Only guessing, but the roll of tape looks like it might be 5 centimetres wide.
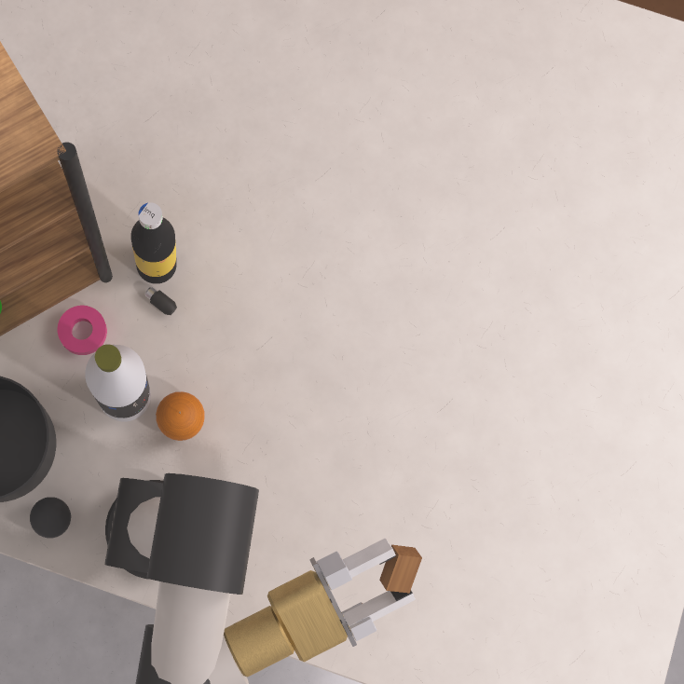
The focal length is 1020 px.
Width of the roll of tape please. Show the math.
Depth ≈ 147.0 cm
Edge pixels: (58, 330), (106, 330)
Apparent size = 106 − 58 = 48 px
Physical size = depth × apparent size / focal length = 147.0 × 48 / 1020 = 6.9 cm
